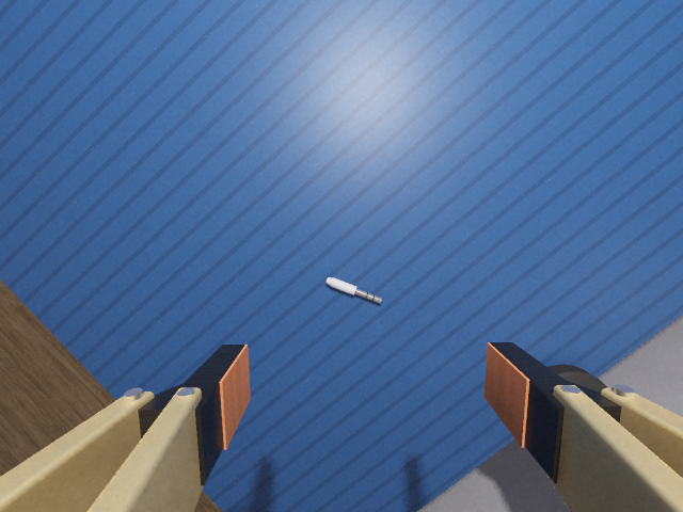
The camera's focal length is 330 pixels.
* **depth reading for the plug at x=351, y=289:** 346 millimeters
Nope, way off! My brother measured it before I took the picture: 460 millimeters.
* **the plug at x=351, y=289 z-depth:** 460 millimeters
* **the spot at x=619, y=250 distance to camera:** 456 millimeters
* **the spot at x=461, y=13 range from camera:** 430 millimeters
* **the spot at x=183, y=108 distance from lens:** 454 millimeters
